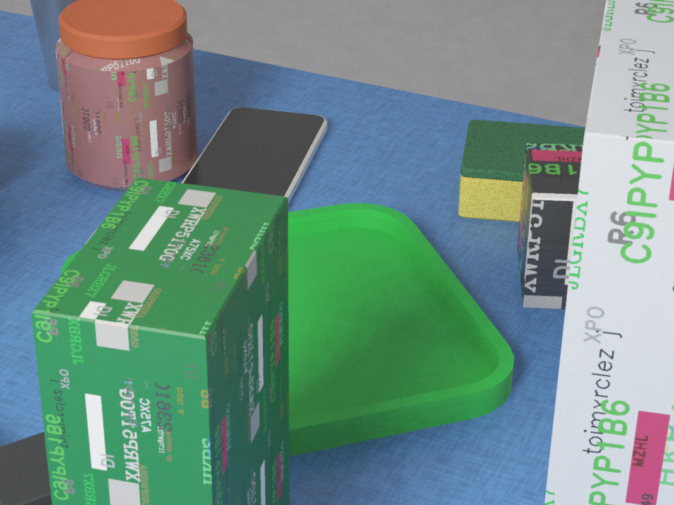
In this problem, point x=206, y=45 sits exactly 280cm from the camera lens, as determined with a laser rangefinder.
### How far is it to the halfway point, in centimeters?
140cm

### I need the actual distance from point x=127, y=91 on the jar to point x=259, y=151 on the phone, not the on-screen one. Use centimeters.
~10.4cm

